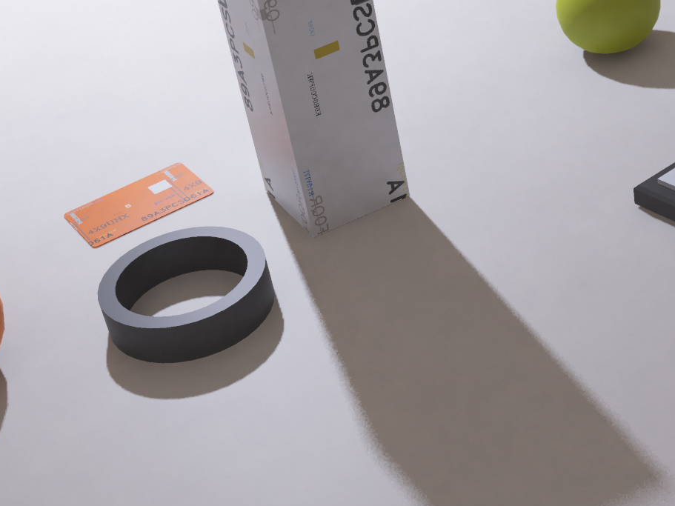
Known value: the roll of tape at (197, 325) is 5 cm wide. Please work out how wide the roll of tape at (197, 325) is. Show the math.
Real size = 5.0 cm, as given
There's nothing to calculate: the width is 5.0 cm.
